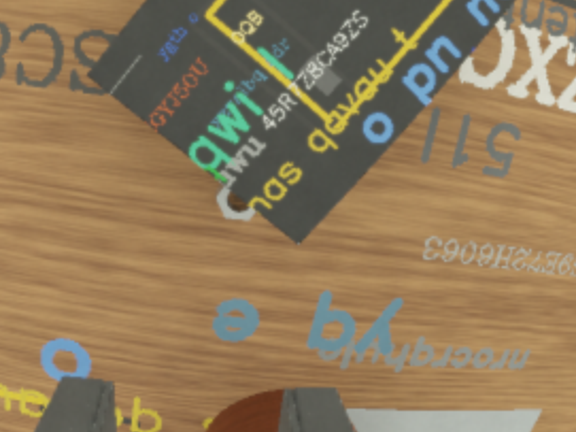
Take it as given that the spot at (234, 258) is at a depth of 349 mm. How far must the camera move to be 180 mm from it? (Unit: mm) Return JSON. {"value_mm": 169}
